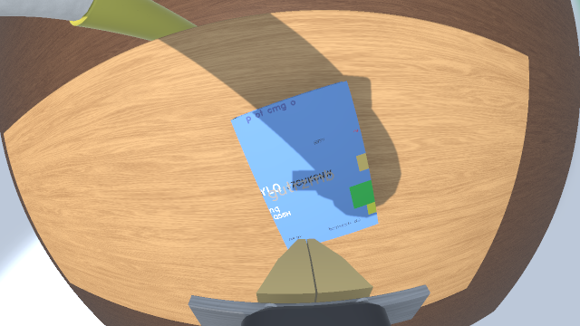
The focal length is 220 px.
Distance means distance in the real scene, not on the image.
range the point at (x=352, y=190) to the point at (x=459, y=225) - 265 millimeters
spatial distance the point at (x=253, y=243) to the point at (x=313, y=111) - 209 millimeters
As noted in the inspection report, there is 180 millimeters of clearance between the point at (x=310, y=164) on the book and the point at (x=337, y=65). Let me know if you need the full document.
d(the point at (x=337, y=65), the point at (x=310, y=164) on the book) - 180 millimeters
